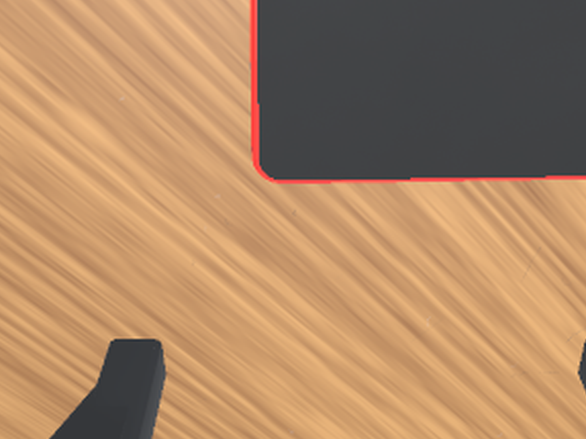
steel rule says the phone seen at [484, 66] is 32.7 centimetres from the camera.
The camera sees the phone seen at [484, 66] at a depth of 32.7 centimetres.
